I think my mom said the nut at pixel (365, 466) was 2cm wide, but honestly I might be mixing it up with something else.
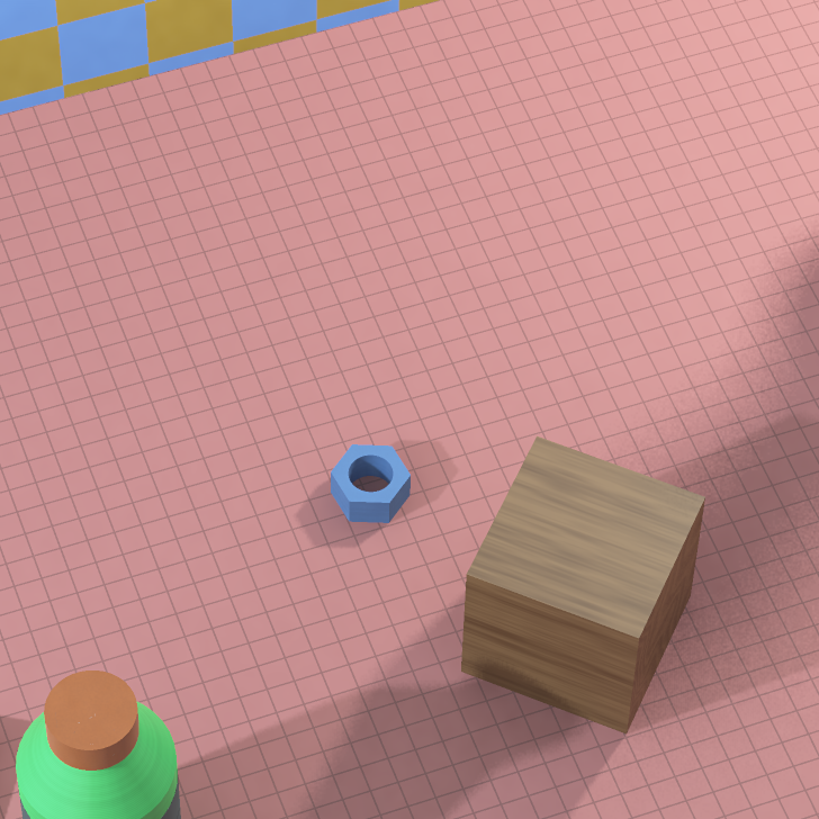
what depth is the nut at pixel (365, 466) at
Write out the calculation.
Actual span ≈ 2.9 cm
Opposite edges: (331, 483), (410, 483)
Span in the image = 410 − 331 = 79 px
Focal length ≈ 3600 px
Distance = focal length × actual span / span in the image = 3600 × 2.9 / 79 = 132.2 cm
